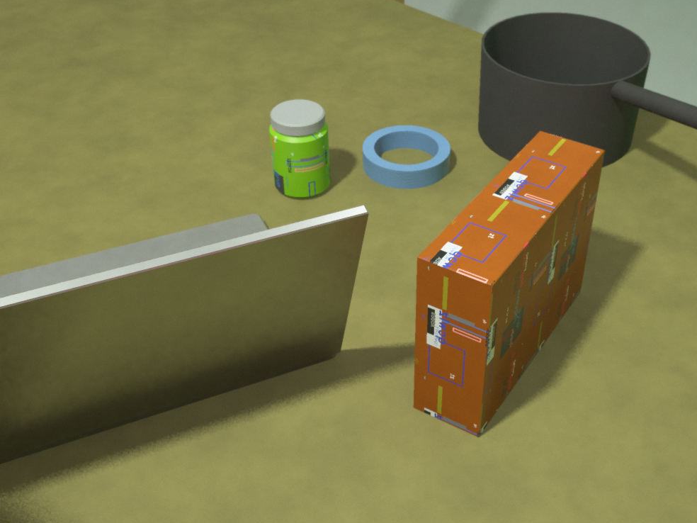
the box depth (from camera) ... 0.66 metres
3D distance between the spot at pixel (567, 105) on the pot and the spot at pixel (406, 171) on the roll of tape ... 0.2 metres
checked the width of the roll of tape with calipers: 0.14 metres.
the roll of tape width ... 0.14 metres
